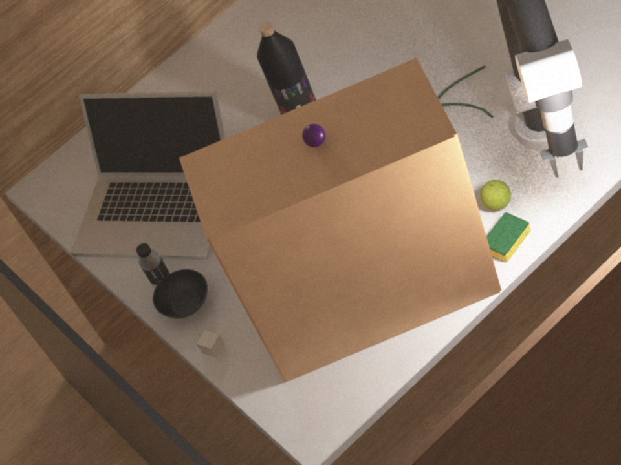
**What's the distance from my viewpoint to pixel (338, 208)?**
2.58 m

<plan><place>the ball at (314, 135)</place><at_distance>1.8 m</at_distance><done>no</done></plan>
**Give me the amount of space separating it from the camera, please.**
2.57 m

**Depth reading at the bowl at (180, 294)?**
3.12 m

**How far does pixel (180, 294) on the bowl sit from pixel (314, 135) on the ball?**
0.7 m

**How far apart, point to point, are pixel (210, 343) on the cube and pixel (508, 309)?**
1.03 m

